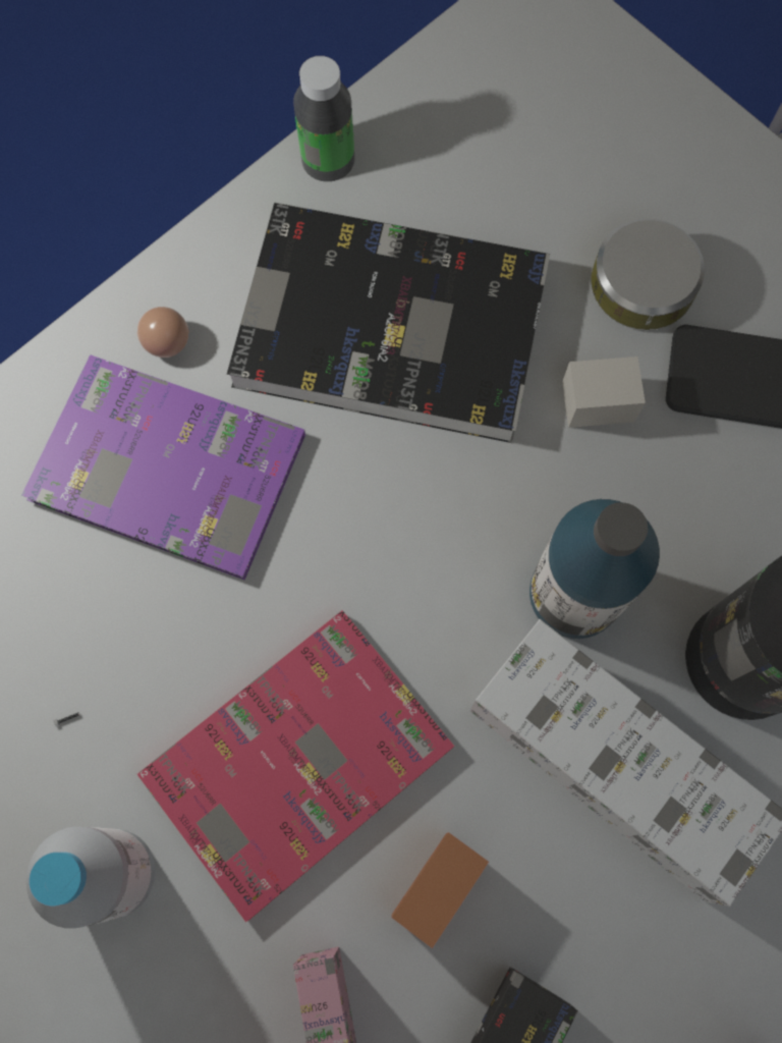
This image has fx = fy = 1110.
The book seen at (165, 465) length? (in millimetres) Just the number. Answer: 183
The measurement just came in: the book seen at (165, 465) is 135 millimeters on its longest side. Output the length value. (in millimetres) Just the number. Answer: 135
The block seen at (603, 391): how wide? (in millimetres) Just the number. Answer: 43
